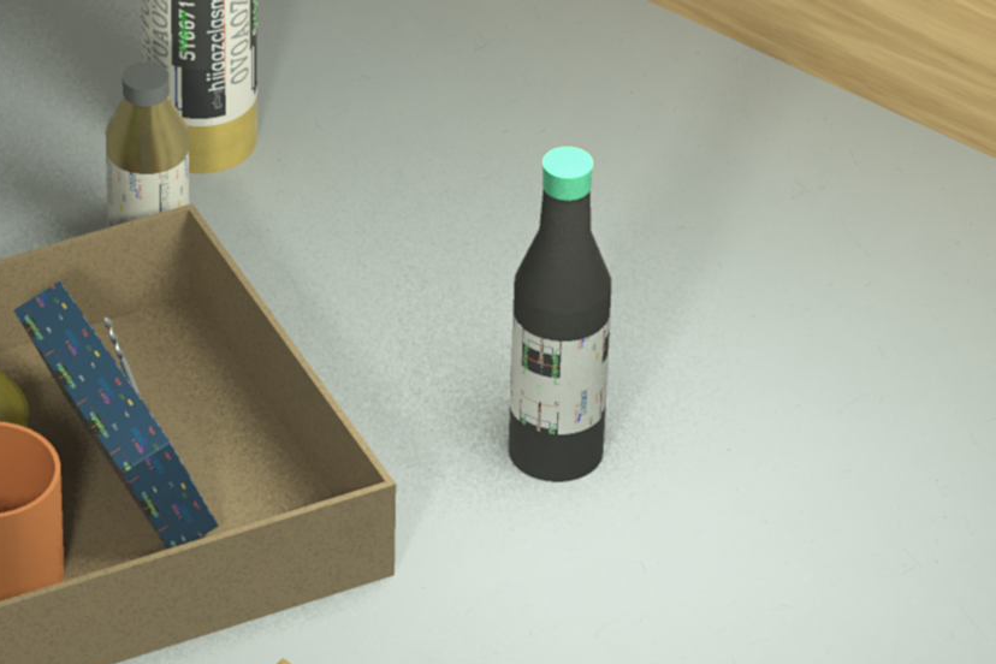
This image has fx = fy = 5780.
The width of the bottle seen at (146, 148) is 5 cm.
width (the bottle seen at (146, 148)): 5 cm.
